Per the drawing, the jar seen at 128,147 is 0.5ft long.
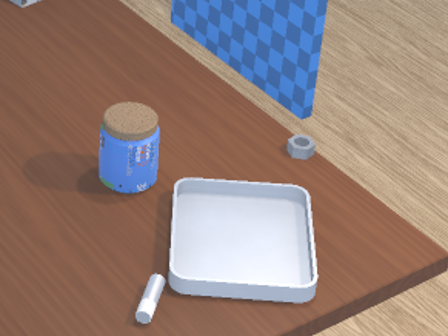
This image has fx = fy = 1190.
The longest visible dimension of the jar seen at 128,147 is 0.5ft.
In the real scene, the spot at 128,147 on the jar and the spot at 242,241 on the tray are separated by 0.8ft, point to point.
